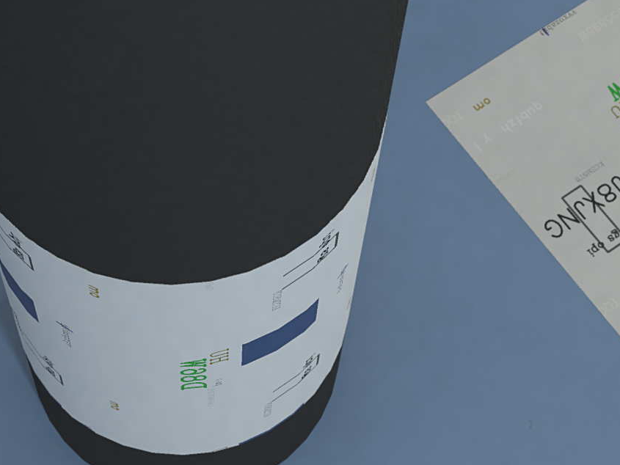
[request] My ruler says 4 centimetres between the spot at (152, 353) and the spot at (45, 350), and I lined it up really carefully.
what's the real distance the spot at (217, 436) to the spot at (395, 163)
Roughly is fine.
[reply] 11 centimetres
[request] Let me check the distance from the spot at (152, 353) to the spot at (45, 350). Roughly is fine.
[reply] 4 centimetres
